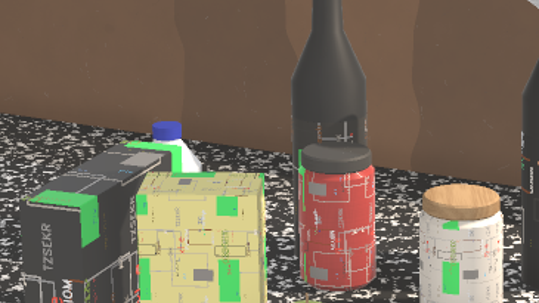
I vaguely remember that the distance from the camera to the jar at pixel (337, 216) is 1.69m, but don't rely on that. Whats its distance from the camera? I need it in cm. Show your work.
Actual span ≈ 7.3 cm
Edges: (299, 217), (374, 215)
Apparent span = √((374 - 299)² + (217 - 215)²) = 75 px
Focal length ≈ 1900 px
Depth = focal length · actual span / apparent span = 1900 · 7.3 / 75 = 184.9 cm
